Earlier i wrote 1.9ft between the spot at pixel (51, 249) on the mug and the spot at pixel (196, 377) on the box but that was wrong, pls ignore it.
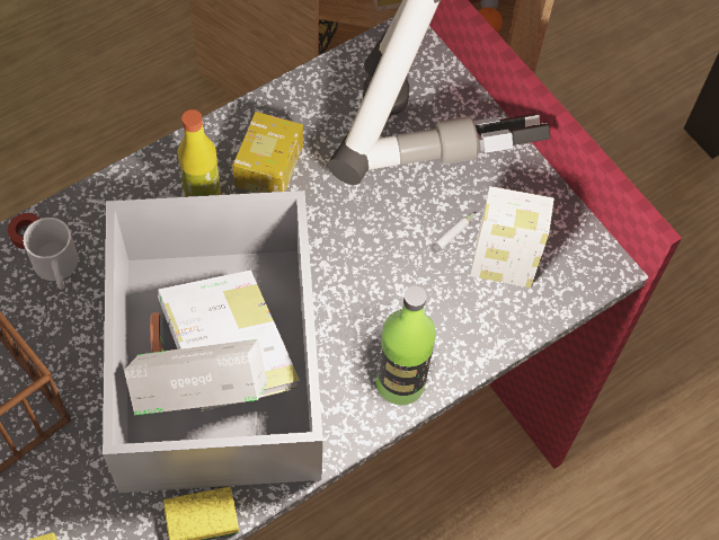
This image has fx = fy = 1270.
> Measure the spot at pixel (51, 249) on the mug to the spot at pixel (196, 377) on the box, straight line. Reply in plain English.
Roughly 1.4ft in a straight line.
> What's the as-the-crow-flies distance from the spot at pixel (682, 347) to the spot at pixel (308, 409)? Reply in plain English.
roughly 4.6ft
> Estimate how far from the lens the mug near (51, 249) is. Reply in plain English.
Estimated at 6.7ft.
